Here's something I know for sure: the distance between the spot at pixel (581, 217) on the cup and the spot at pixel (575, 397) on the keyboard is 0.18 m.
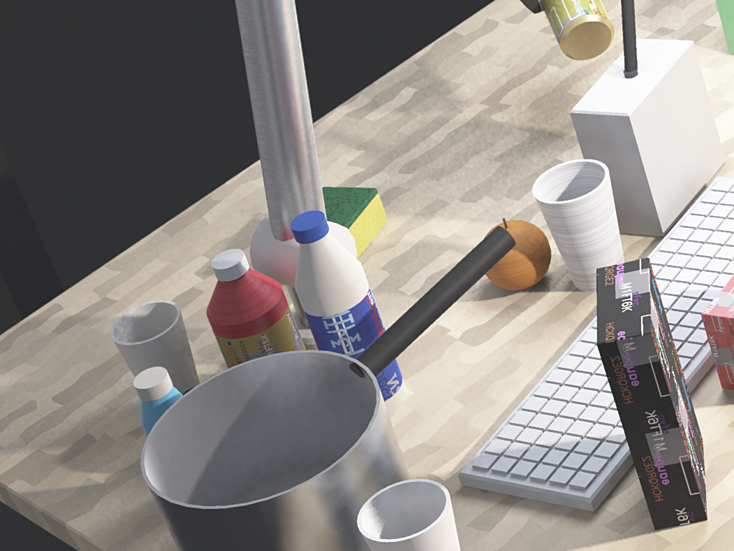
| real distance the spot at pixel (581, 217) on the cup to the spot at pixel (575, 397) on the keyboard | 0.18 m |
